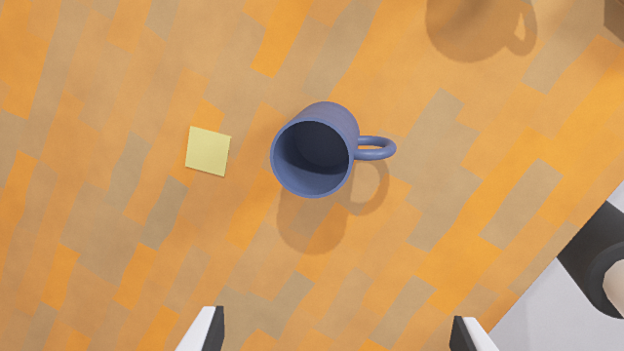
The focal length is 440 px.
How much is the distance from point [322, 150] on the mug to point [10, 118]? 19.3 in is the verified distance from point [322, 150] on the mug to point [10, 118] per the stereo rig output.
19.3 in.
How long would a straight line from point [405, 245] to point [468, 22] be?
12.2 in.
